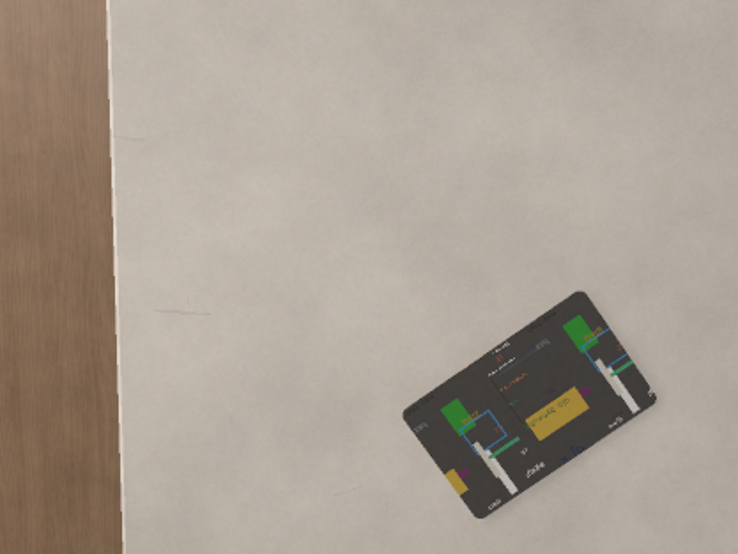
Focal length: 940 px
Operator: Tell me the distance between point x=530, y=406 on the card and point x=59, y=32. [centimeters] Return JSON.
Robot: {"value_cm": 101.1}
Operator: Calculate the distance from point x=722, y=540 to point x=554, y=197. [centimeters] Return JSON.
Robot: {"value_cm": 15.3}
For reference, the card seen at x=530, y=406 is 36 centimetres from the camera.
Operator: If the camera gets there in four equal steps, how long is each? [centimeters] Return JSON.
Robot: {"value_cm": 9}
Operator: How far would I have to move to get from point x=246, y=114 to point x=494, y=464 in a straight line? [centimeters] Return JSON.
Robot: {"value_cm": 16.4}
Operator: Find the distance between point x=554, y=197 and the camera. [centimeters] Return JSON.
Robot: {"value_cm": 35.1}
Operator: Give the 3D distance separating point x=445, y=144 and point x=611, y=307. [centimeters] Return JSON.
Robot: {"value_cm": 8.9}
